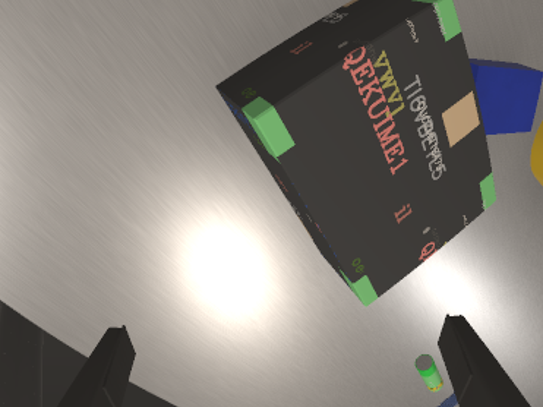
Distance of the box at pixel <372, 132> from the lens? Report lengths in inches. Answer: 6.7
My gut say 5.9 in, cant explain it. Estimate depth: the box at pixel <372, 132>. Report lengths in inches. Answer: 6.7
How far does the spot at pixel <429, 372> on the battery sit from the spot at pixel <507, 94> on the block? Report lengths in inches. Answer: 10.6
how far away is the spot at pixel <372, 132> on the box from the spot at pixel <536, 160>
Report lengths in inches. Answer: 8.8
